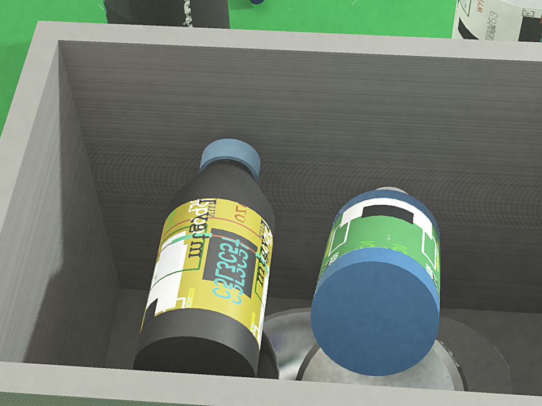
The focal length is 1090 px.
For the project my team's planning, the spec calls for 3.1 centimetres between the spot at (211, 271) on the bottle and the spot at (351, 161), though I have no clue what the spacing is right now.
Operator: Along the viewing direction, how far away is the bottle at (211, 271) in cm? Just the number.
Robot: 47
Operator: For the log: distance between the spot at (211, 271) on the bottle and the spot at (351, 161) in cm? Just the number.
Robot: 13.7
